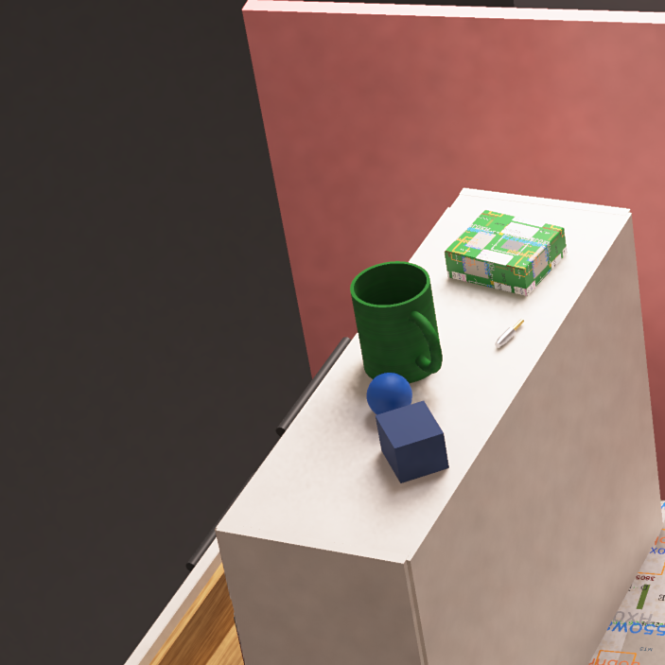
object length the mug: 0.1 m.
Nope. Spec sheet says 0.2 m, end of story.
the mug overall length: 0.2 m.
